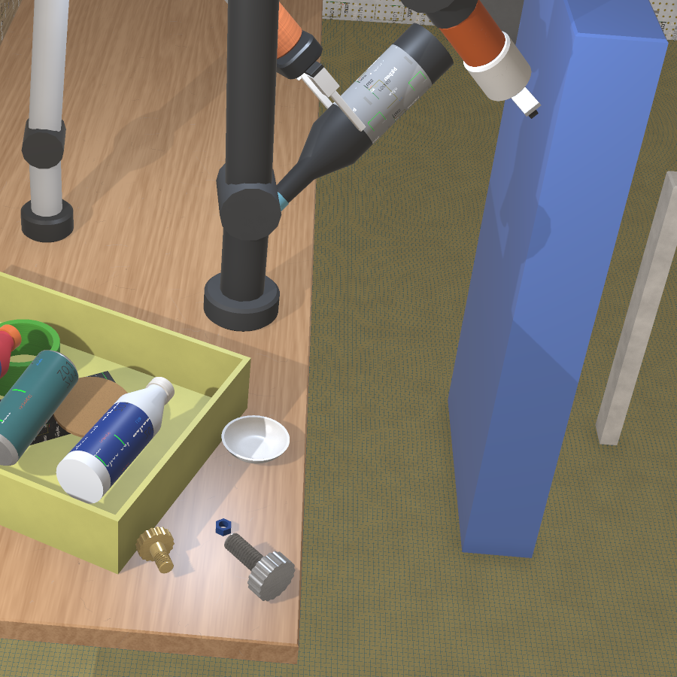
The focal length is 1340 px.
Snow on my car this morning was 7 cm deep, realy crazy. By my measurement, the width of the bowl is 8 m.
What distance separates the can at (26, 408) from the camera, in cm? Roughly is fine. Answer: 141 cm.
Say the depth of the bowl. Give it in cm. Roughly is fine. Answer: 152 cm.
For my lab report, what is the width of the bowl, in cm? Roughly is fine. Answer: It looks closer to 8 cm, so I'd double-check that 8 m.
